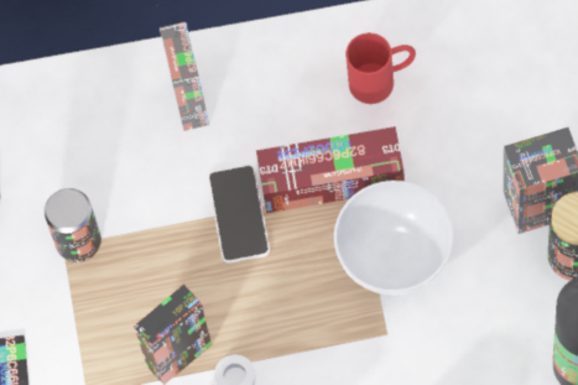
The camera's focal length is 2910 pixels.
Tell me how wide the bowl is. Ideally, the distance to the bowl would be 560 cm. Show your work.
Depth: about 405.5 cm
Opposite edges: (334, 237), (452, 237)
Span in pixels = 452 - 334 = 118 px
Actual span = depth * span in pixels / focal length = 405.5 * 118 / 2910 = 16.4 cm
